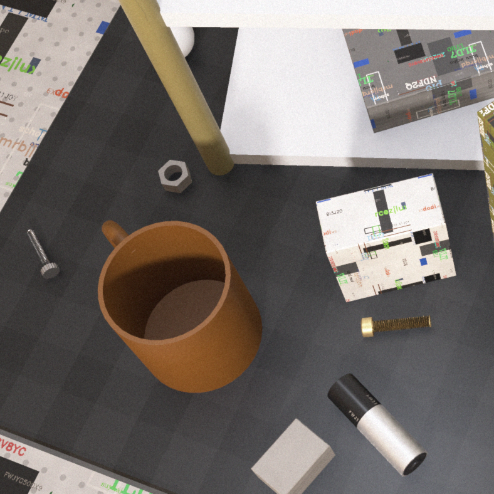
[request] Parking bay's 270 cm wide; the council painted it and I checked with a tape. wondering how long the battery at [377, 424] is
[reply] About 7.3 cm
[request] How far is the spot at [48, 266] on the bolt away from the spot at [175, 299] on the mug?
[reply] About 9 cm
